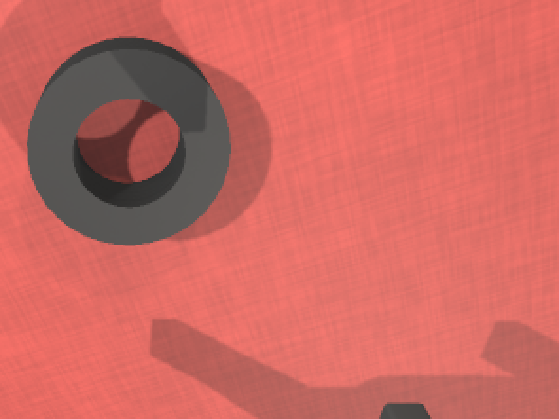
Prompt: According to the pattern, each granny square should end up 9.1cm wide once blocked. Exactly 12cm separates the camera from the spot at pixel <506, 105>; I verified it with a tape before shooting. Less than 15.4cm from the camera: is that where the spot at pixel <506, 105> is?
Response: Yes

